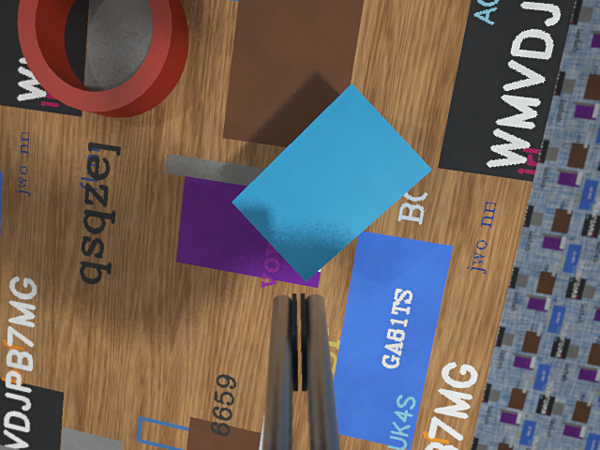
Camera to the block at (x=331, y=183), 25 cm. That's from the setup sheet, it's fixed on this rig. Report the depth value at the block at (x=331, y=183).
25 cm
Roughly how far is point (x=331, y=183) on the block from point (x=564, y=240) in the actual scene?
Approximately 130 cm
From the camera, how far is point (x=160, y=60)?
Approximately 30 cm
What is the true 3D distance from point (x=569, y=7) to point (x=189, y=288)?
Approximately 38 cm
